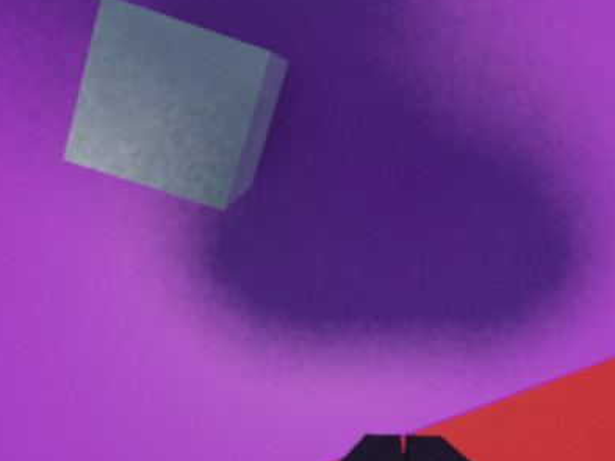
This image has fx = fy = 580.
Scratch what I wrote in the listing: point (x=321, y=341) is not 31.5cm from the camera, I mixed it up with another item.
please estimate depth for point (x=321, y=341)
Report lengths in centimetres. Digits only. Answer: 16.9
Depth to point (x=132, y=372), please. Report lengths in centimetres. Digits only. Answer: 17.5
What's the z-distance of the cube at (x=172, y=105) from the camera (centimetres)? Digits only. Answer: 12.2
